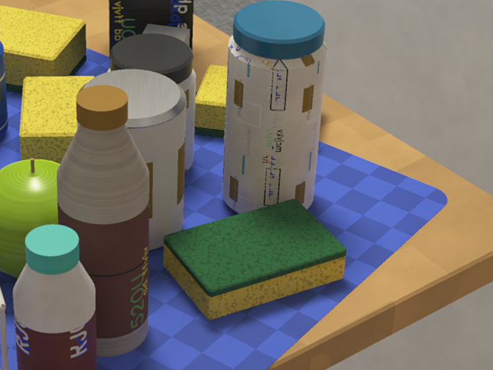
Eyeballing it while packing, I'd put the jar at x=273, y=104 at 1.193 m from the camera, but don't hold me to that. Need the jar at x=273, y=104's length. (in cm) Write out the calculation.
Distance from the camera ≈ 95.7 cm
Opposite edges: (270, 204), (279, 0)
Apparent span = √((279 - 270)² + (204 - 0)²) = 204 px
Focal length ≈ 1370 px
True span = distance from the camera × apparent span / focal length = 95.7 × 204 / 1370 = 14.3 cm
